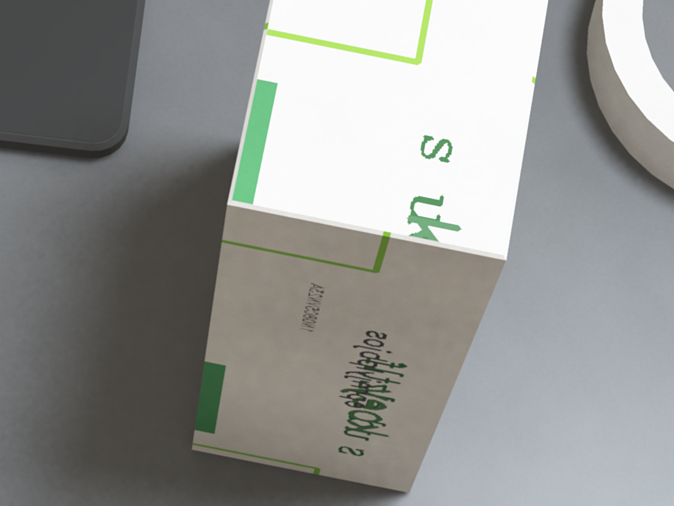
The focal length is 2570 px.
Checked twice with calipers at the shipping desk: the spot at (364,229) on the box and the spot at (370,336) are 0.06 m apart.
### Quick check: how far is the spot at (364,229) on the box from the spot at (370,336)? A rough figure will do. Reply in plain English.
A string stretched from the spot at (364,229) on the box to the spot at (370,336) would measure 0.06 m.

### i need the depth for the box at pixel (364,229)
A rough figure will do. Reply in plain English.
Relative to the camera, the box at pixel (364,229) sits at a depth of 0.55 m.

